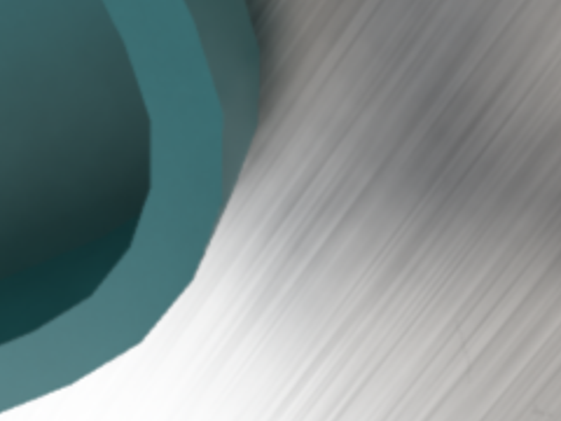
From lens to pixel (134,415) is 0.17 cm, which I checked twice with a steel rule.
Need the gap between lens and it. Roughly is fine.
About 19 cm, going by the photo. Is 0.17 cm a typo?

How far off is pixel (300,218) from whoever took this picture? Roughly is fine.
17 cm

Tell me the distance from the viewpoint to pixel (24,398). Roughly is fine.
14 cm

